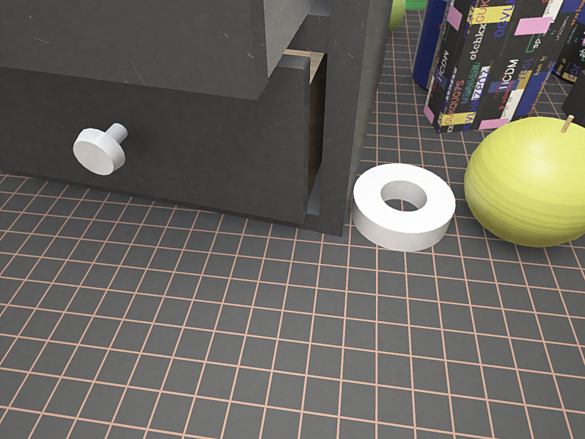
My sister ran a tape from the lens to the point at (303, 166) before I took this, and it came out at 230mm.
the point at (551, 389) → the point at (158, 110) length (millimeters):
254
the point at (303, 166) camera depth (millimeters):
230
